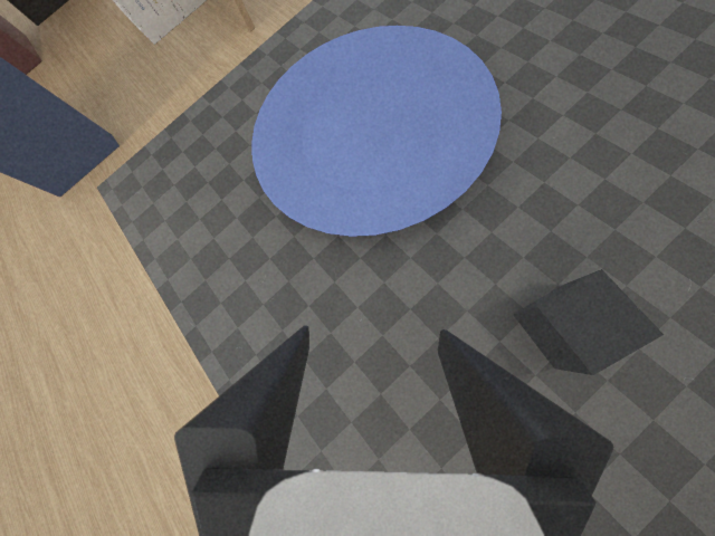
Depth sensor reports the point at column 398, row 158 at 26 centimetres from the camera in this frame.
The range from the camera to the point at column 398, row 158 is 26 centimetres.
